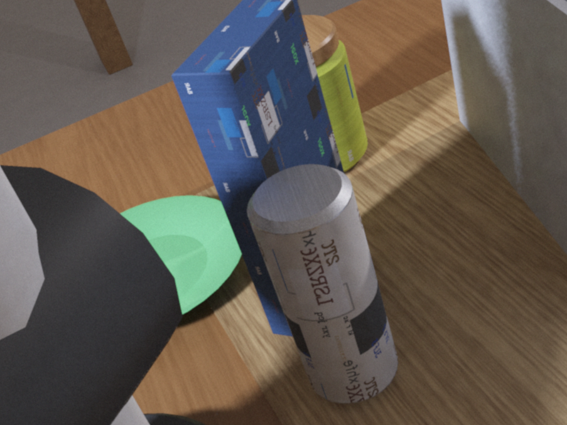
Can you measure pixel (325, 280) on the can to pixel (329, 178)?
5 centimeters
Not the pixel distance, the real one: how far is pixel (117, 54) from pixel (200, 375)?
279 centimeters
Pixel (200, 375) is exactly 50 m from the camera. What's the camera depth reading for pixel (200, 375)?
Roughly 49.6 centimeters. The 50 m figure must have the wrong number or unit.
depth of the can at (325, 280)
38.5 centimeters
